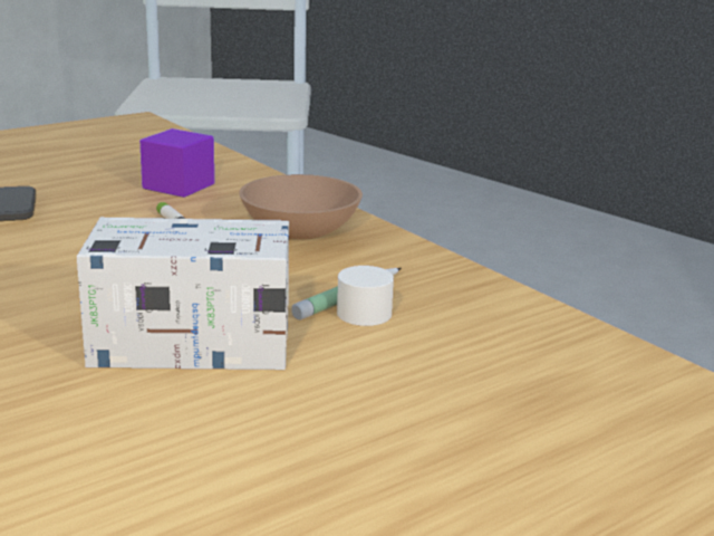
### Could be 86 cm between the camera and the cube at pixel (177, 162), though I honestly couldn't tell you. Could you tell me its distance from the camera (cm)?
Close to 88.9 centimetres.

